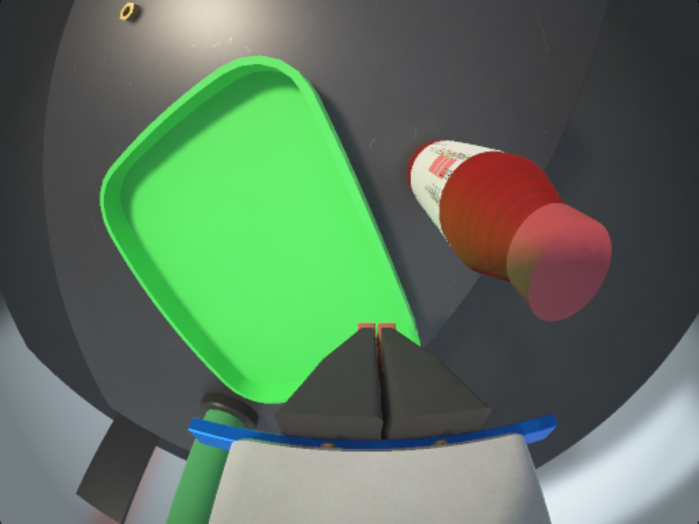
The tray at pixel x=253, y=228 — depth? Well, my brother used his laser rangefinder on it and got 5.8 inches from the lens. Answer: 5.8 inches
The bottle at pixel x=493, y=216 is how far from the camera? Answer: 2.2 inches
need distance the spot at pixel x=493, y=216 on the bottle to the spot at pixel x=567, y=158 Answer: 36.5 inches
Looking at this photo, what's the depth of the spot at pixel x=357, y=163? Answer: 5.2 inches
